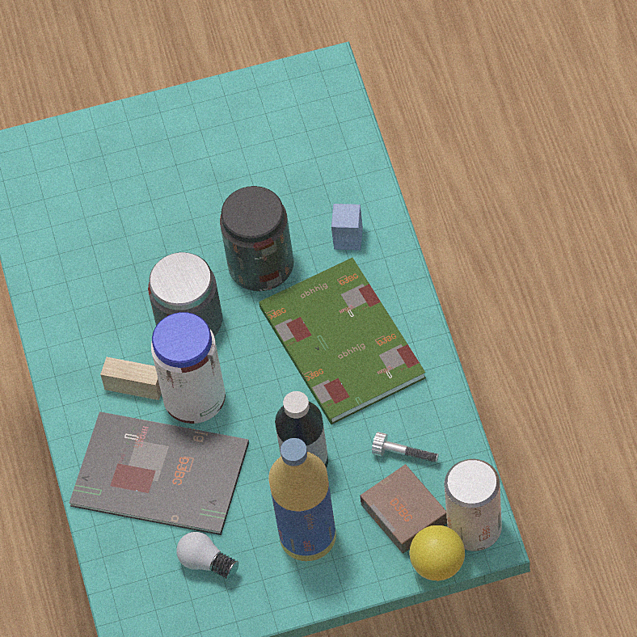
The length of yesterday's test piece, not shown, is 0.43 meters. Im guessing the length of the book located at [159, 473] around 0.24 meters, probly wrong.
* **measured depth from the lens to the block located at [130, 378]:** 3.68 meters
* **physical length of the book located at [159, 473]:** 0.19 meters
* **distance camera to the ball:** 3.53 meters
